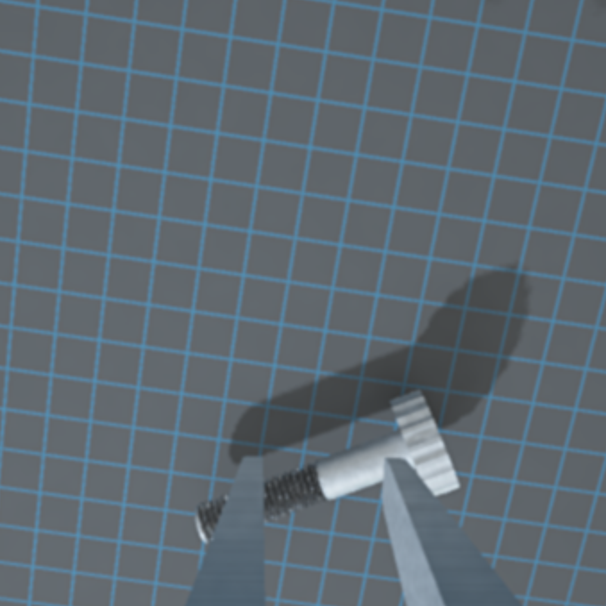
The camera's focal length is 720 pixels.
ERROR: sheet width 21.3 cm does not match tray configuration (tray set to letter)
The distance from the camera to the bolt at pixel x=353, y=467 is 14.1 cm.
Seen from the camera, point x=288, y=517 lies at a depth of 15.9 cm.
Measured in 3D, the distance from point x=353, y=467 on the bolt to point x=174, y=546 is 4.6 cm.
